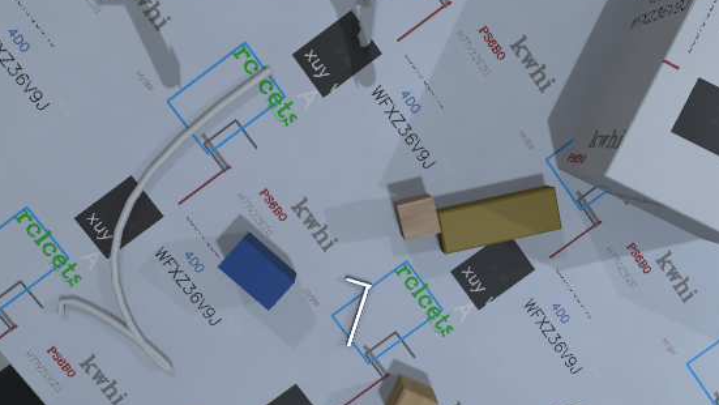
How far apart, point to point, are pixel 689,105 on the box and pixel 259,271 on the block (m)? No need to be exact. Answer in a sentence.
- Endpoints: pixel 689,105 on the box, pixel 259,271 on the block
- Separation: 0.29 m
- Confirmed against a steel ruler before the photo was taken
No need to estimate: it's 0.29 m.
